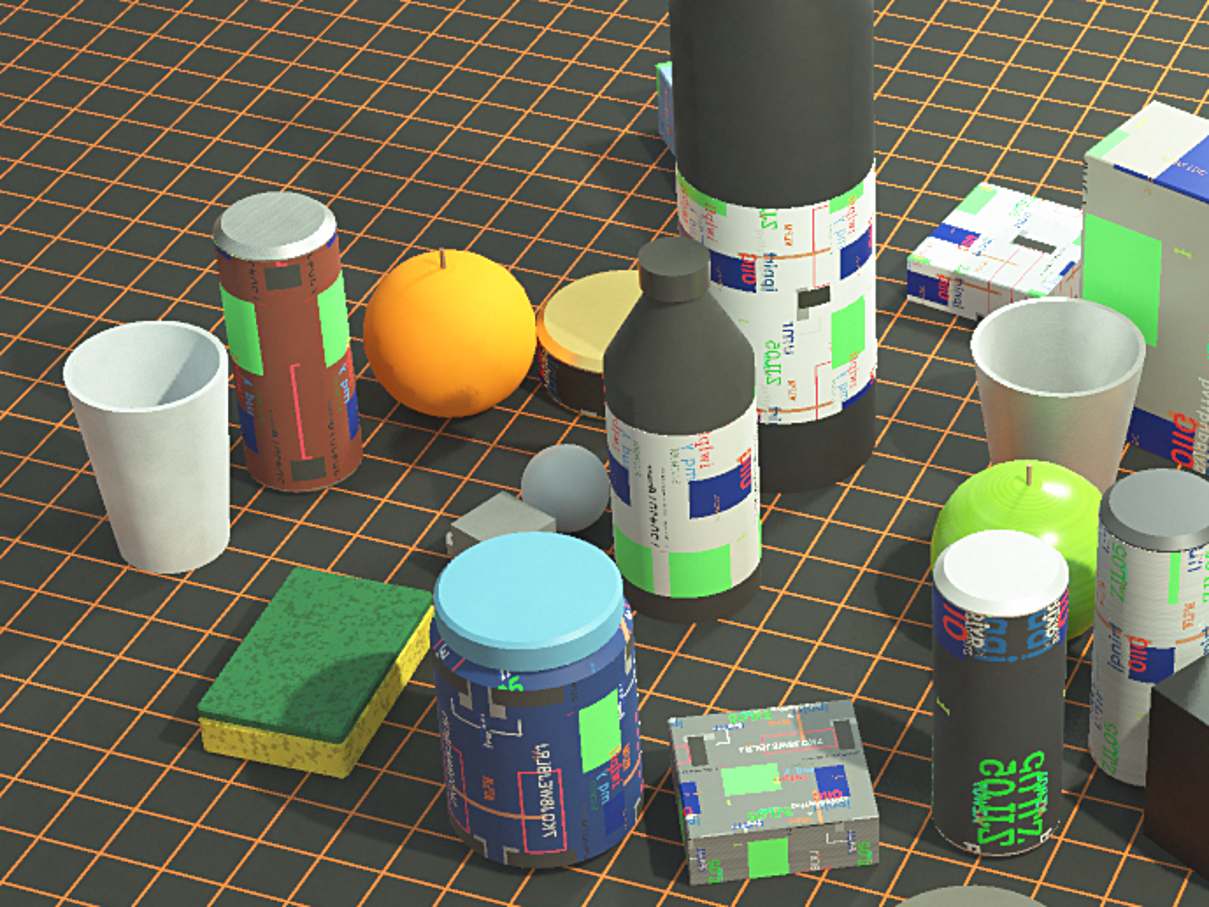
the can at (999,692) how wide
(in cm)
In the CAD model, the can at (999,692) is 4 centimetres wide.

4 centimetres

